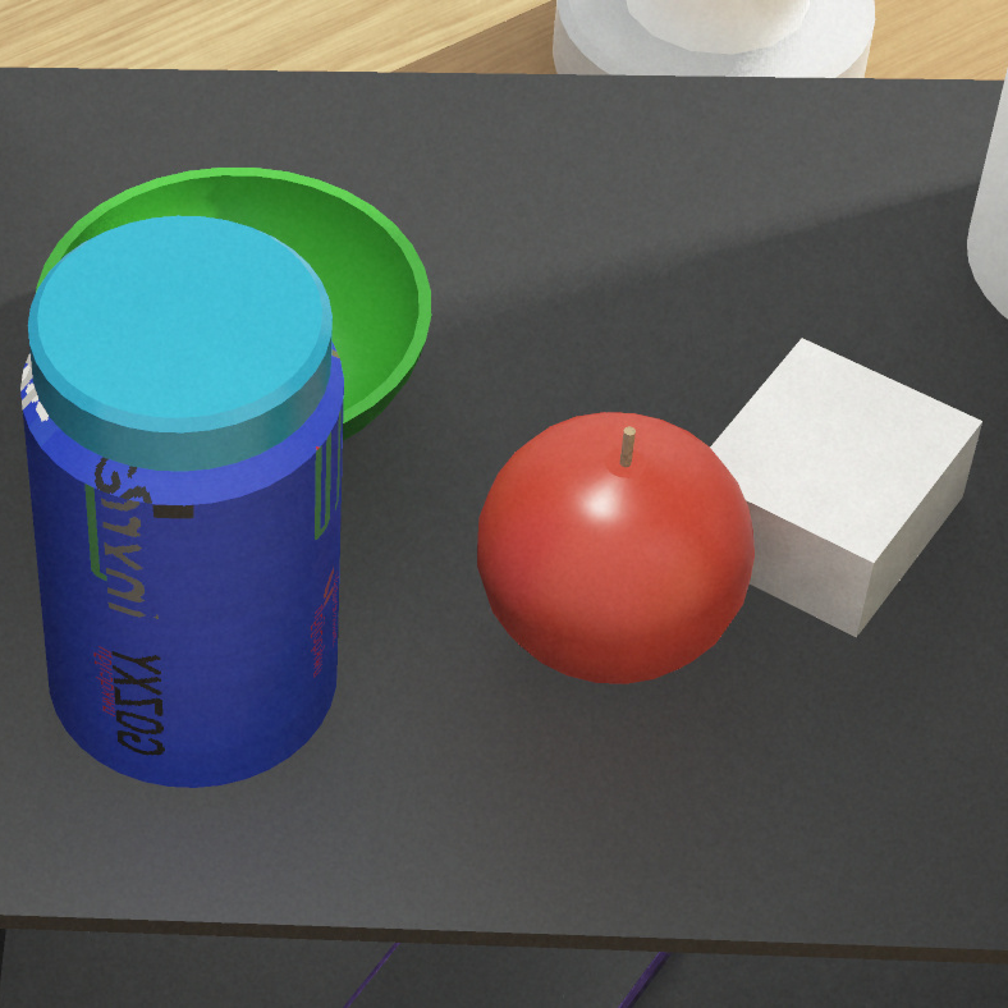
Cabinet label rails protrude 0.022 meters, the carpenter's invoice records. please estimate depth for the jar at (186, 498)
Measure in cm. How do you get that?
Actual size ≈ 6.3 cm
Edges: (31, 502), (340, 502)
Size in the image = 340 - 31 = 309 px
Focal length ≈ 2960 px
Distance = focal length · actual size / size in the image = 2960 · 6.3 / 309 = 60.3 cm
